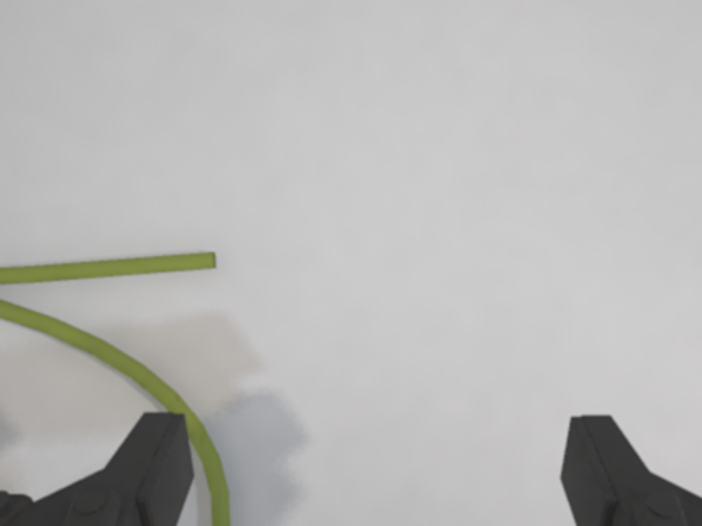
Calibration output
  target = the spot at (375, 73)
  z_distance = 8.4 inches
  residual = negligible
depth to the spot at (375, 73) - 8.4 inches
